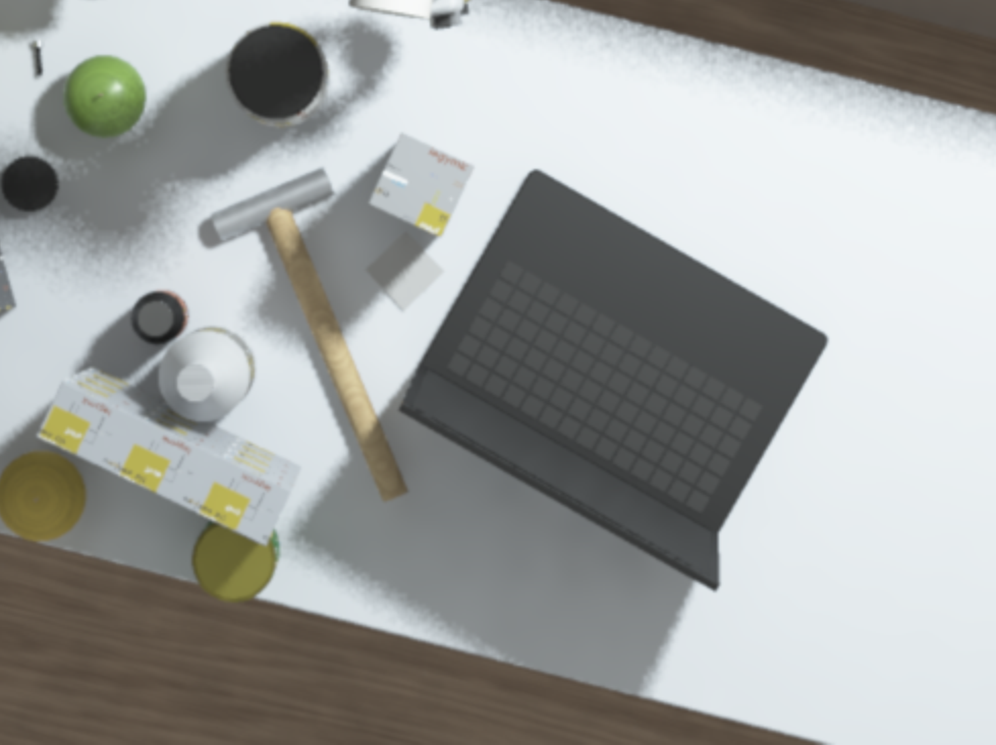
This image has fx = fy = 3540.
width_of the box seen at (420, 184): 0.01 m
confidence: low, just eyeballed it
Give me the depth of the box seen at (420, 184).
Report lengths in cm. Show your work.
True span ≈ 6.5 cm
Opposite edges: (386, 168), (456, 201)
Apparent span = sqrt((456 - 386)^2 + (201 - 168)^2) = 77 px
Depth = focal length * true span / apparent span = 3540 * 6.5 / 77 = 298.8 cm
